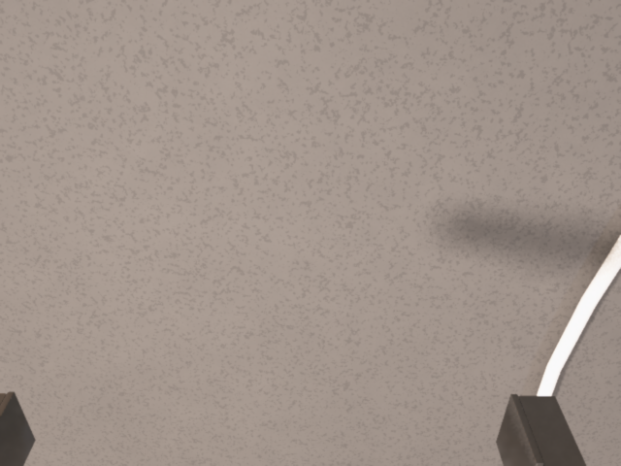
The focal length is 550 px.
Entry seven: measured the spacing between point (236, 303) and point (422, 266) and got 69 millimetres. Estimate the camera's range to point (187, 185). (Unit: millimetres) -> 177
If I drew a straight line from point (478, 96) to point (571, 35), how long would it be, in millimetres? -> 27
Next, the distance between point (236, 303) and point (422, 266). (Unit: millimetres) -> 69
